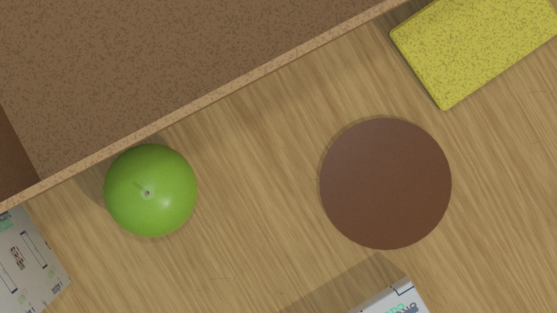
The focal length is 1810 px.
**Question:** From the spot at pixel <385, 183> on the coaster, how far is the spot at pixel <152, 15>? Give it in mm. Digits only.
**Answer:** 197

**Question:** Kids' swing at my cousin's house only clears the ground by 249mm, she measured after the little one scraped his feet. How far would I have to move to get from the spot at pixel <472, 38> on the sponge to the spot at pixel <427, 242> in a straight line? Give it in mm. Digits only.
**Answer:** 145

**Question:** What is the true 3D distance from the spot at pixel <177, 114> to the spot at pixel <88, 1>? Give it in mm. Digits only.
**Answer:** 240

